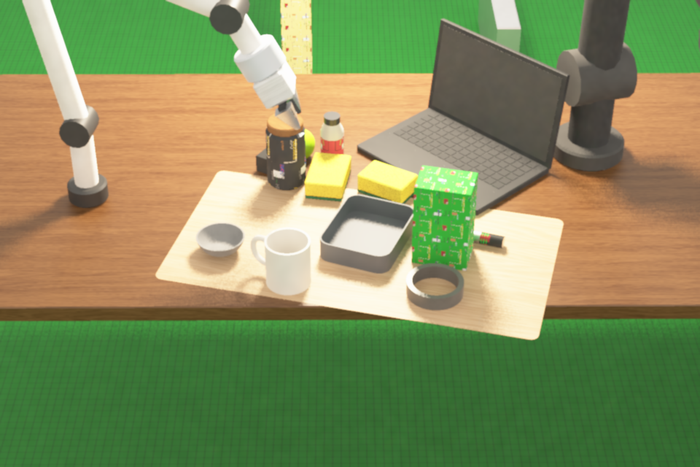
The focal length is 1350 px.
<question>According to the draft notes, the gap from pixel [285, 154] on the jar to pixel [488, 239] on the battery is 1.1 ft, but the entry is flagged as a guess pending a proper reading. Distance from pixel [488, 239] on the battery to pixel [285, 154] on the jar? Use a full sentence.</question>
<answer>Measured point to point, pixel [285, 154] on the jar and pixel [488, 239] on the battery are 1.3 ft apart.</answer>
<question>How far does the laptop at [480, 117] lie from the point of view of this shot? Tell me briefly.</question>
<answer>The depth of the laptop at [480, 117] is 8.3 ft.</answer>
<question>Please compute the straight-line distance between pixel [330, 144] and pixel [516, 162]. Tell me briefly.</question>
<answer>Straight-line distance, pixel [330, 144] to pixel [516, 162]: 1.1 ft.</answer>
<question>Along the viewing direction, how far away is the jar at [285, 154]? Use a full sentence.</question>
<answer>In camera coordinates, the jar at [285, 154] has a depth of 7.8 ft.</answer>
